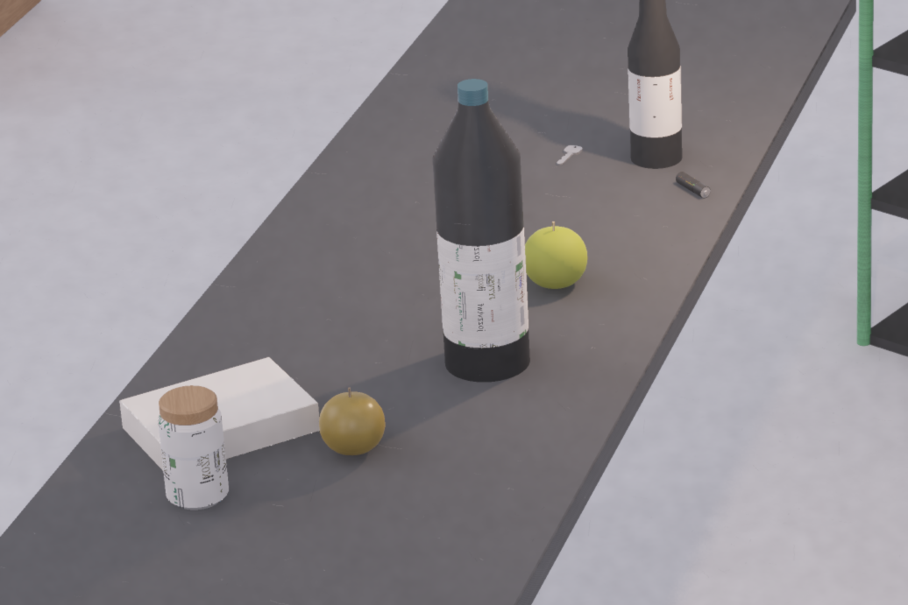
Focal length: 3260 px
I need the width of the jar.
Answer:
about 0.06 meters
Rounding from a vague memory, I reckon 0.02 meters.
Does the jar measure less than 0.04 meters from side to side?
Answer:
no
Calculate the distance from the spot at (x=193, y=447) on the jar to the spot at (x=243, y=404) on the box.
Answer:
about 0.16 meters
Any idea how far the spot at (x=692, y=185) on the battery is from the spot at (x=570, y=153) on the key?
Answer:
about 0.18 meters
